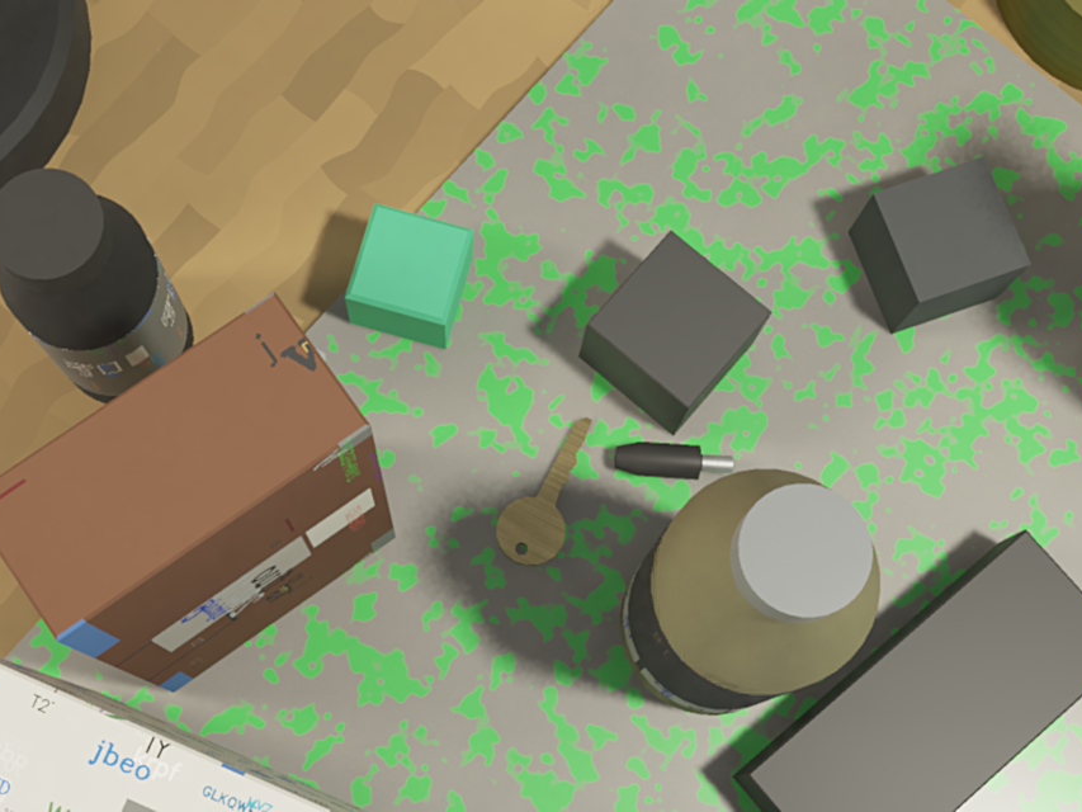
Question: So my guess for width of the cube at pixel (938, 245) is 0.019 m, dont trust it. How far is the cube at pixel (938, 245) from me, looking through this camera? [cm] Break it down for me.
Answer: True size ≈ 4.9 cm
Opposite edges: (865, 274), (1008, 215)
Size in pixels = sqrt((1008 - 865)^2 + (274 - 215)^2) = 155 px
Focal length ≈ 1780 px
Distance = focal length * true size / size in pixels = 1780 * 4.9 / 155 = 56.3 cm
